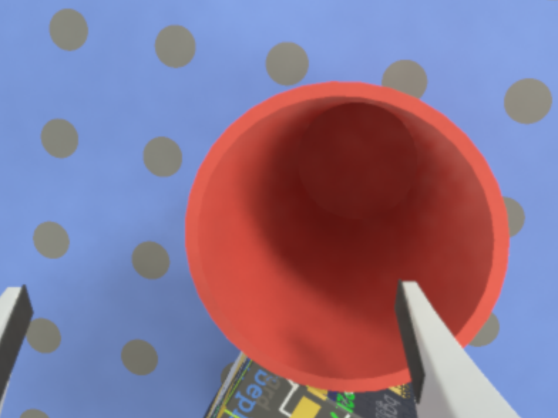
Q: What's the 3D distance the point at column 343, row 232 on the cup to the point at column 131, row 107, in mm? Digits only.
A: 92
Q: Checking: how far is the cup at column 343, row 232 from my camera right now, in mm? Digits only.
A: 225
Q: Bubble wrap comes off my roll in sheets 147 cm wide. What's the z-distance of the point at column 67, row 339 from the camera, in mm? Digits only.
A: 273
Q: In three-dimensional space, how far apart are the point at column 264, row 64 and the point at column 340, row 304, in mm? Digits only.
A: 96
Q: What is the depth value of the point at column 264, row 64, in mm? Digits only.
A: 232
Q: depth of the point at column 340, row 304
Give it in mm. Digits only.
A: 179
